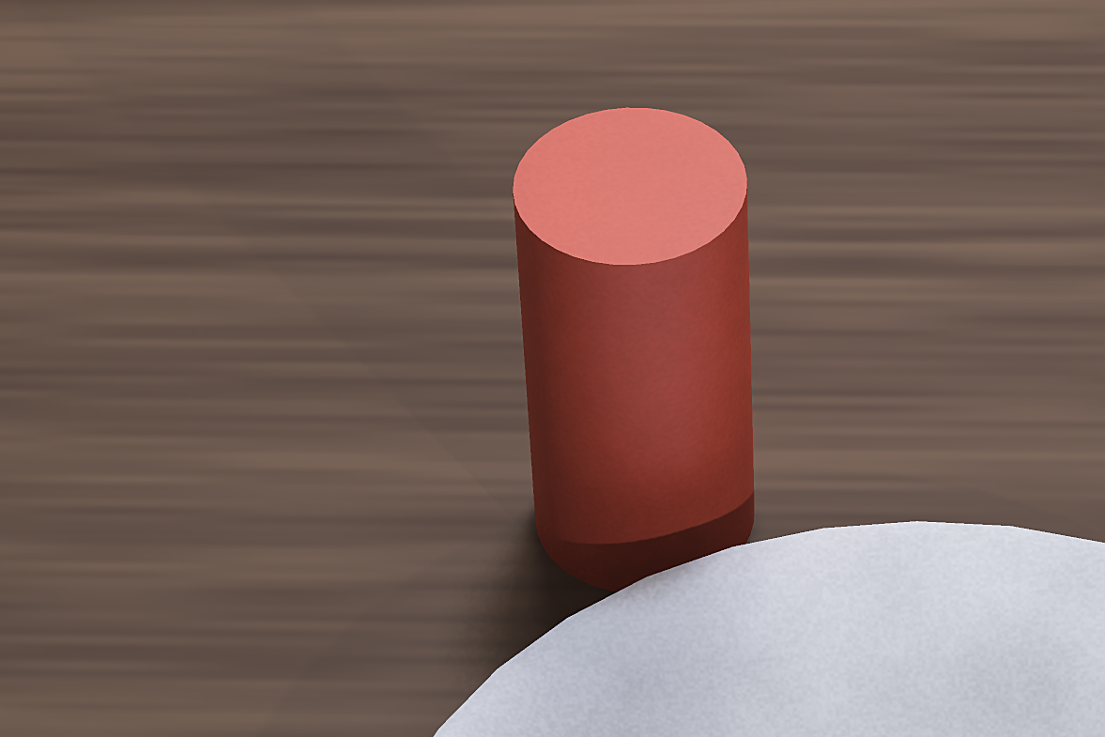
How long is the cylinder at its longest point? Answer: 69 mm
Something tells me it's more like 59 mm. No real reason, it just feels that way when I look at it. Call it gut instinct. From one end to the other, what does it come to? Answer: 69 mm
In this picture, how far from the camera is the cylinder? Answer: 667 mm
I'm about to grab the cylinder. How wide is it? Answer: 32 mm
